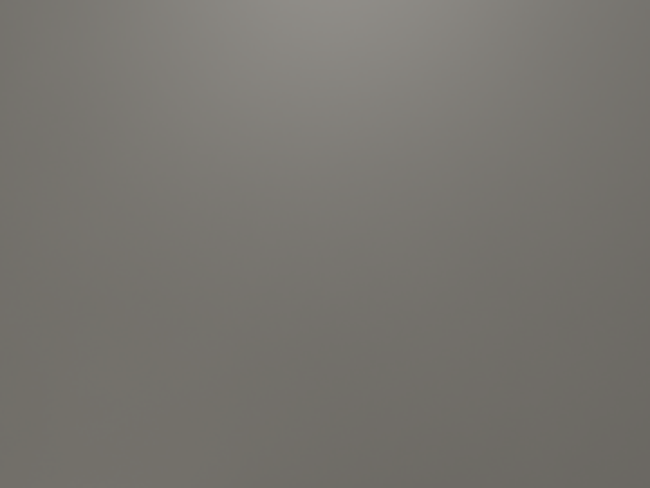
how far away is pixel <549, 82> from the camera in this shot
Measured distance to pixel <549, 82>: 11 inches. 11 inches
